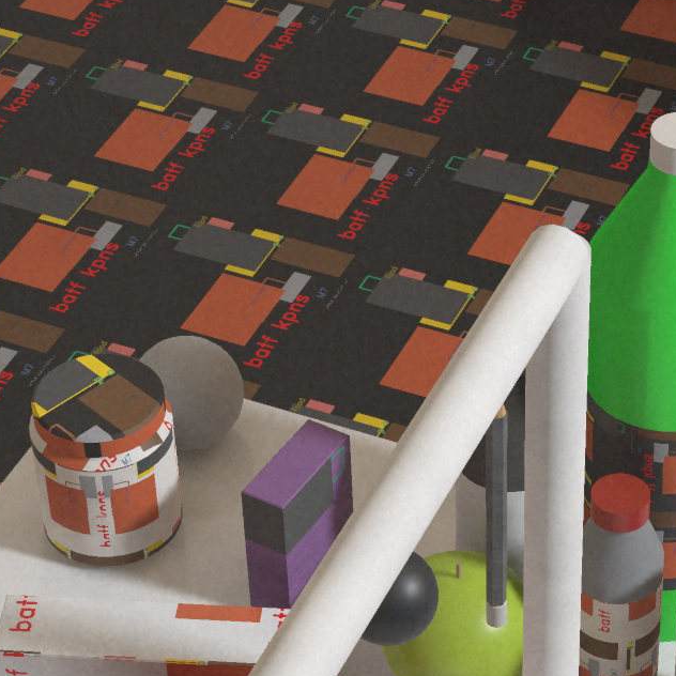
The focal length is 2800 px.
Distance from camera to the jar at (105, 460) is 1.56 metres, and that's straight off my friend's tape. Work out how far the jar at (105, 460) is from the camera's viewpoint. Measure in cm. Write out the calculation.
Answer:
Distance from the camera: about 156.0 cm (from the question)
Answer: 156.0 cm
